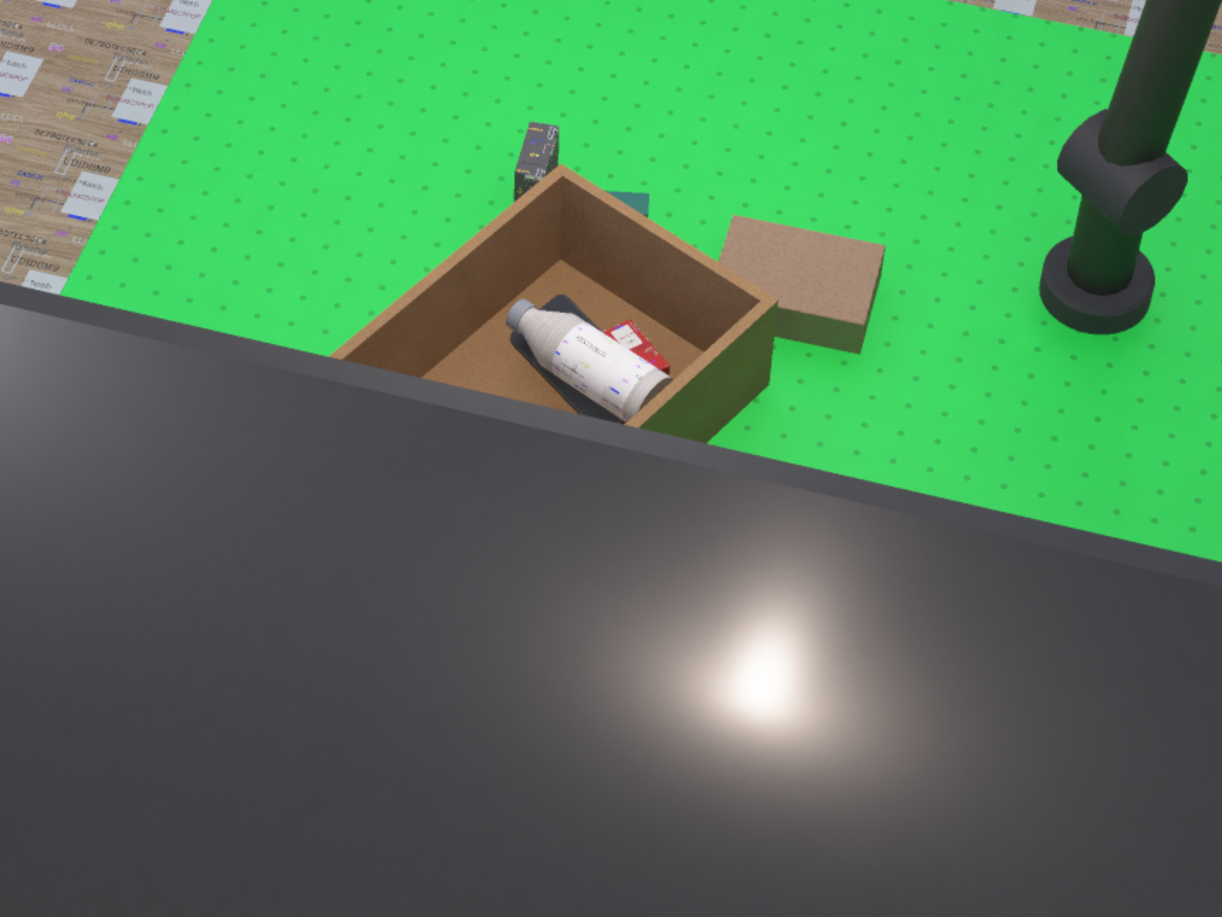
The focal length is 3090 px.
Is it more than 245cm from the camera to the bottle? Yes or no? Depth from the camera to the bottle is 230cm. No.
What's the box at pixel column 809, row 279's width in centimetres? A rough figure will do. 11cm
